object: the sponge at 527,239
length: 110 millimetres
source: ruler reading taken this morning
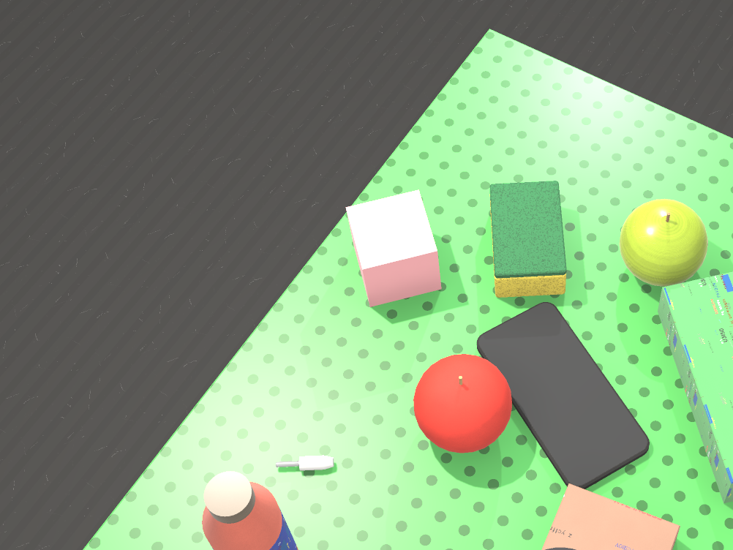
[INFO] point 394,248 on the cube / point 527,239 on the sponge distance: 126 millimetres.
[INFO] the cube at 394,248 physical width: 71 millimetres.
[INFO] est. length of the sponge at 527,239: 110 millimetres.
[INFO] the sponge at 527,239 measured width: 66 millimetres.
